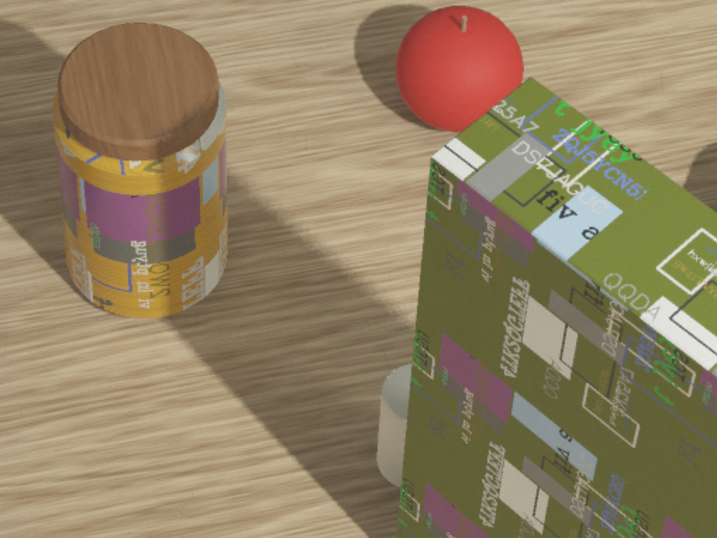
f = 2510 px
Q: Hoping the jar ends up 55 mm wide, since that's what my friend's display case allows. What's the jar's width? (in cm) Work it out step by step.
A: Depth: about 120.7 cm
Endpoints: (59, 171), (226, 169)
Size in the image = sqrt((226 - 59)^2 + (171 - 169)^2) = 167 px
Physical size = depth * size in the image / focal length = 120.7 * 167 / 2510 = 8.0 cm
